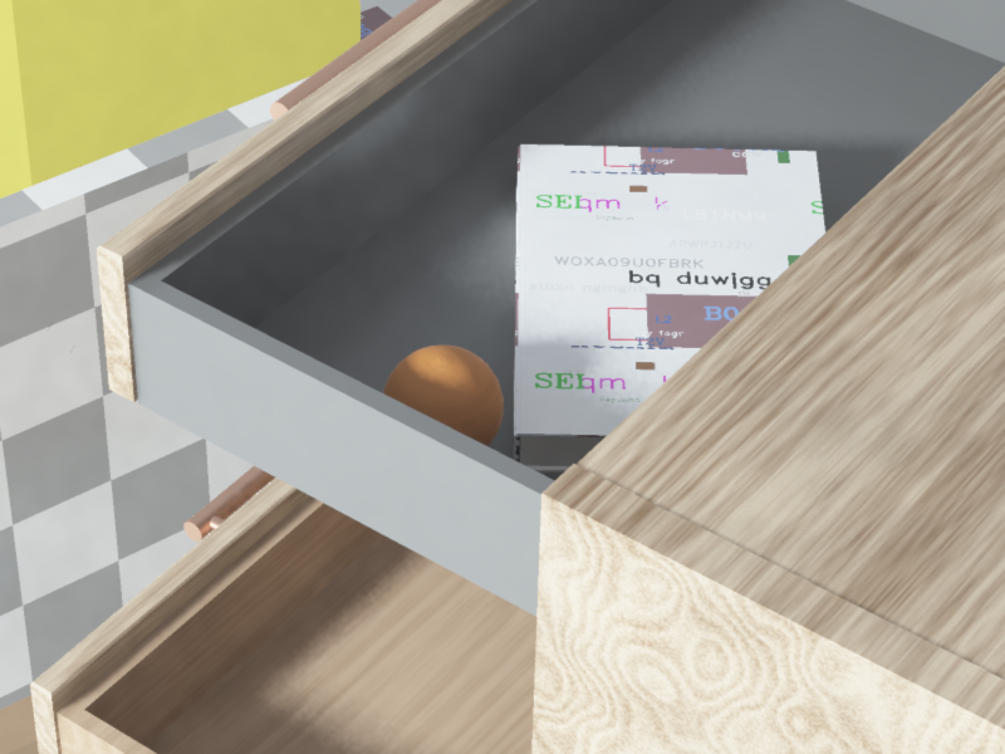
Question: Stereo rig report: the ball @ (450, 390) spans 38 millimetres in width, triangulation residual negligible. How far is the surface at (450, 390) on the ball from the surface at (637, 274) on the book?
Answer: I get 115 millimetres.

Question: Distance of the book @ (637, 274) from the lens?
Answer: Depth: 1059 millimetres.

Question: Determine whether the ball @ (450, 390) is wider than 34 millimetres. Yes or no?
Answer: Yes

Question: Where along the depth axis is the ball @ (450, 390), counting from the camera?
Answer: Depth: 976 millimetres.

